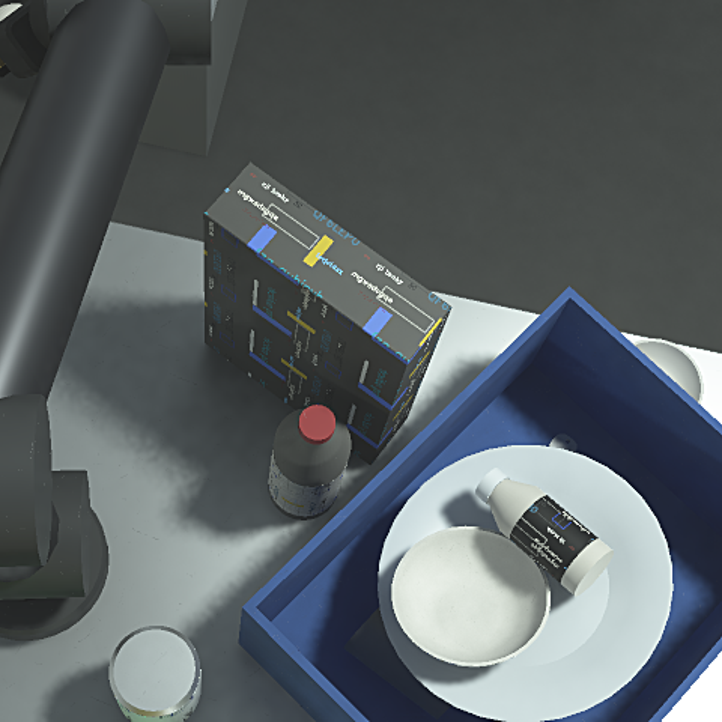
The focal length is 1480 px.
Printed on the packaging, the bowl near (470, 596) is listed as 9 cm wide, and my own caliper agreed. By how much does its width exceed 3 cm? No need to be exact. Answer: 6 cm
